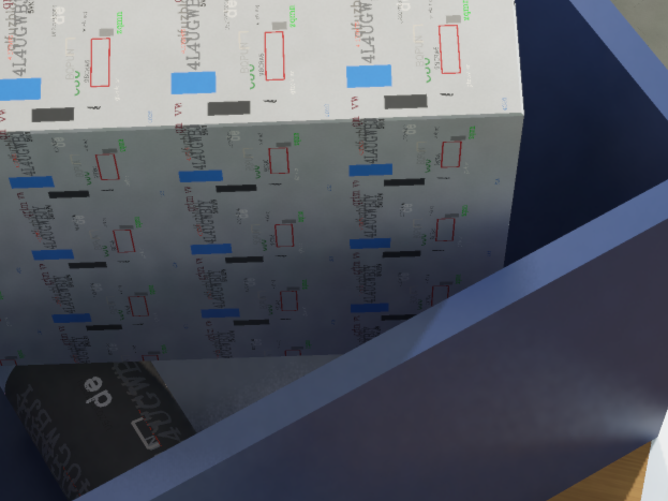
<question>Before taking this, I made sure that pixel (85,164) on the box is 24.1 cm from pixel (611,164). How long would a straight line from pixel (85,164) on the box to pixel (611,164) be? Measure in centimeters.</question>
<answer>24.1</answer>
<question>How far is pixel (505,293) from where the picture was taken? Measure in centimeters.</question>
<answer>82.2</answer>
